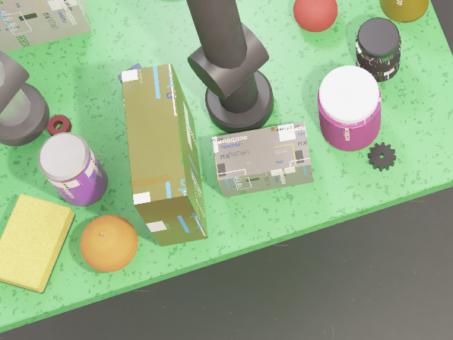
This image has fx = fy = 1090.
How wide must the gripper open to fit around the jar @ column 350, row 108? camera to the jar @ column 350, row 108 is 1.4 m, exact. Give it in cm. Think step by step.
Depth ≈ 140.0 cm (your figure)
Edges: (318, 108), (380, 108)
Span in the image = 380 − 318 = 62 px
Physical span = depth × span in the image / focal length = 140.0 × 62 / 1090 = 8.0 cm
